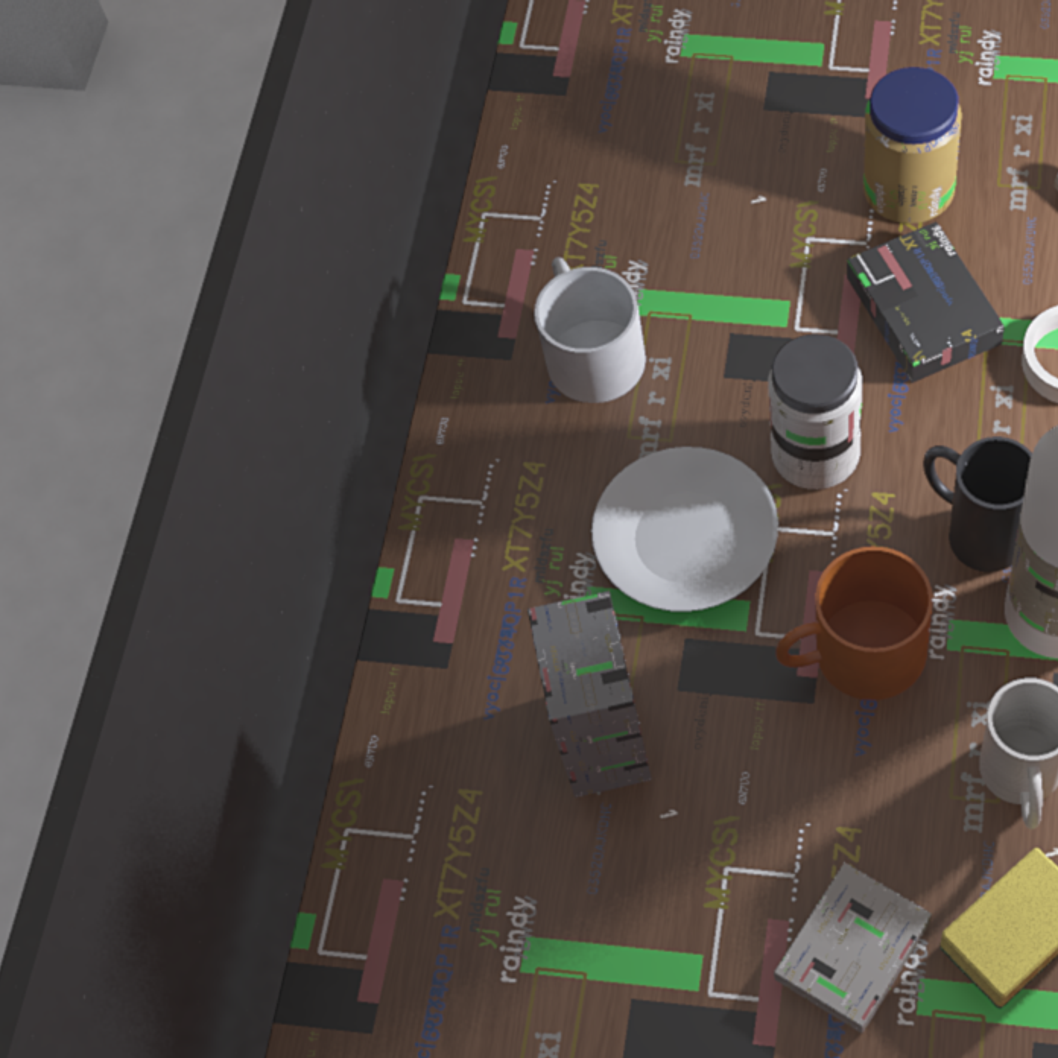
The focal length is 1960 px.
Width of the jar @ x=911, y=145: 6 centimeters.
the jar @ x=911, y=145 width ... 6 centimeters
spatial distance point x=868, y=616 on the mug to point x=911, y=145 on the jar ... 31 centimeters
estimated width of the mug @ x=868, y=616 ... 8 centimeters
